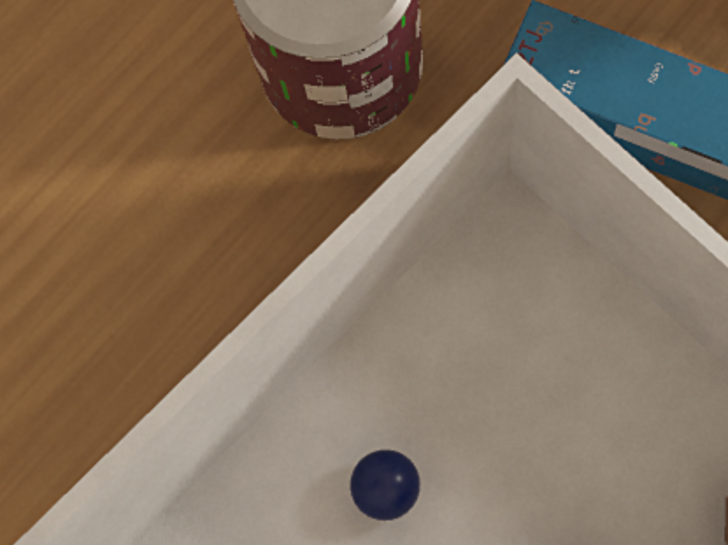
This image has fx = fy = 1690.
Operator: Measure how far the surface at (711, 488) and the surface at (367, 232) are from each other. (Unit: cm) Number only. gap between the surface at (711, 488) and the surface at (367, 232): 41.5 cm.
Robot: 41.5
